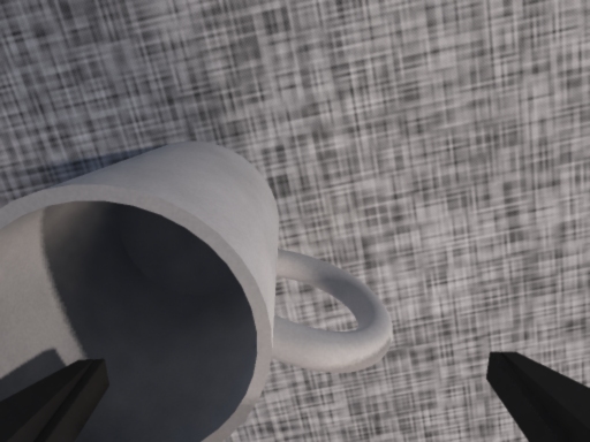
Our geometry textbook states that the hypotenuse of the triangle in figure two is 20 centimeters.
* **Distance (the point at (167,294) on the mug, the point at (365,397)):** 10.2 centimeters
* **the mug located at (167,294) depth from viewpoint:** 16.7 centimeters
